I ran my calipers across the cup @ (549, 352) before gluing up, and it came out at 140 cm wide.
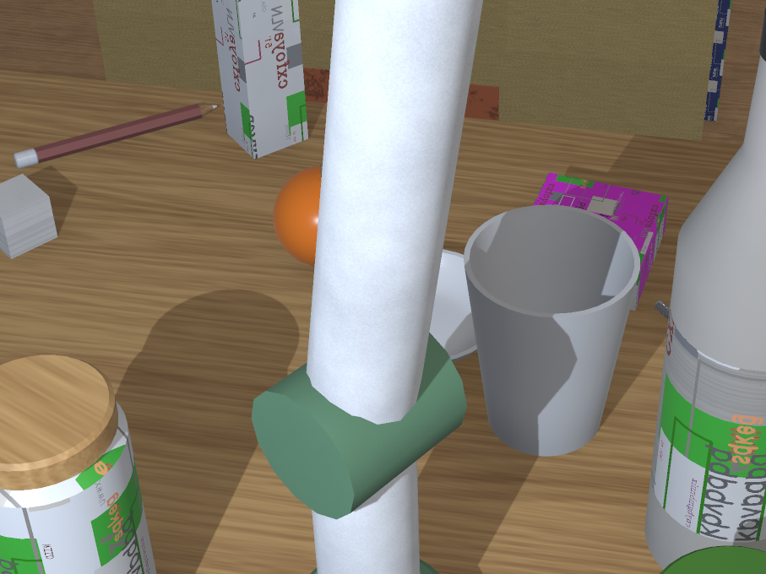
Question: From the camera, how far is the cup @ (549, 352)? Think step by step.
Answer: 140 cm can't be right, so I'll go by the picture.
Physical span: about 7.8 cm
Edges: (476, 341), (627, 317)
Span in pixels = sqrt((627 - 476)^2 + (341 - 317)^2) = 153 px
Focal length: about 1470 px
Distance from the camera = focal length * physical span / span in pixels = 1470 * 7.8 / 153 = 74.9 cm
